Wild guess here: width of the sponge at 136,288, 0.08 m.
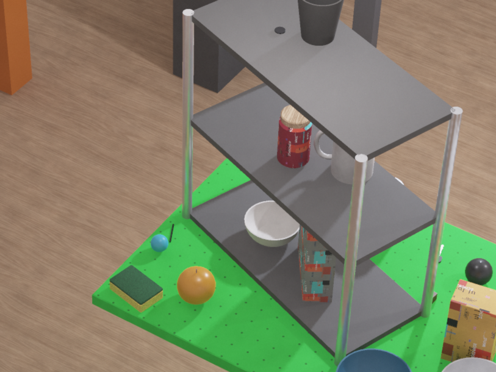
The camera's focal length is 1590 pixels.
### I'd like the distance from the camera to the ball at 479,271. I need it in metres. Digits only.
3.2

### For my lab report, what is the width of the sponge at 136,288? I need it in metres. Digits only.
0.07

